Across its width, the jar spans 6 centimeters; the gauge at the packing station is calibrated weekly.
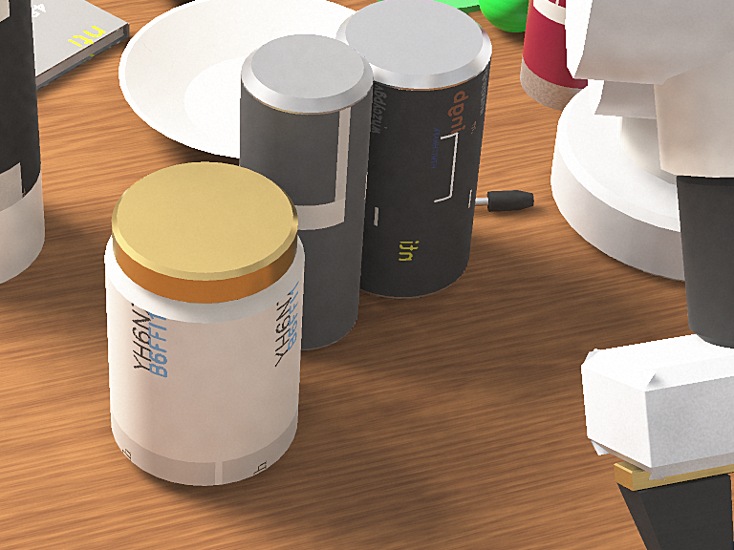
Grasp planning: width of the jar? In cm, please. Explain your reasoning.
Physical size ≈ 6.0 cm (from the question)
So the width is 6.0 cm.
